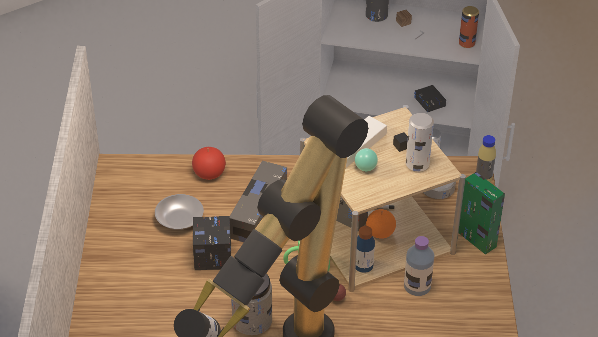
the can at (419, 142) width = 0.05 metres
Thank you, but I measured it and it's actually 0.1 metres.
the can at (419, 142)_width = 0.1 metres
